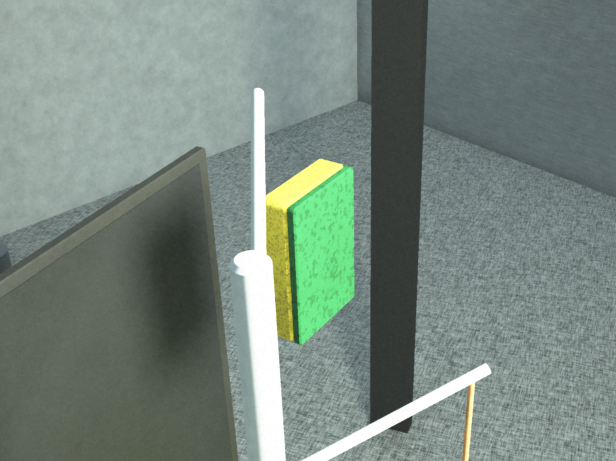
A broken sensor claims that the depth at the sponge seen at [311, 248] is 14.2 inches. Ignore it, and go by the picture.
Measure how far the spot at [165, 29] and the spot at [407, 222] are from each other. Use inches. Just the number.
70.6

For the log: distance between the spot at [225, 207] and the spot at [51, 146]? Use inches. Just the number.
27.2

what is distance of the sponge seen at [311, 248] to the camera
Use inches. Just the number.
19.6

